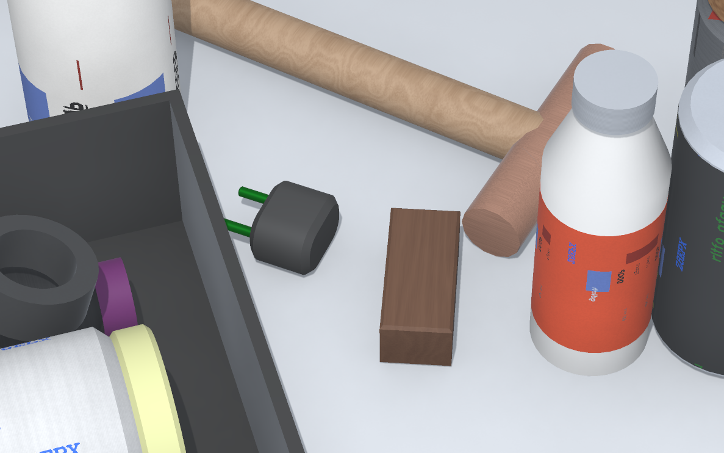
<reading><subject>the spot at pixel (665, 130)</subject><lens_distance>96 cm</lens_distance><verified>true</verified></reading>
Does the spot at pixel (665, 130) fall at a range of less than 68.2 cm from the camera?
no
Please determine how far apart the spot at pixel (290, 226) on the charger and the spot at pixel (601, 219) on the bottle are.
14.8 cm
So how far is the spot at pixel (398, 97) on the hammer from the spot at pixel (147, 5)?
12.9 cm
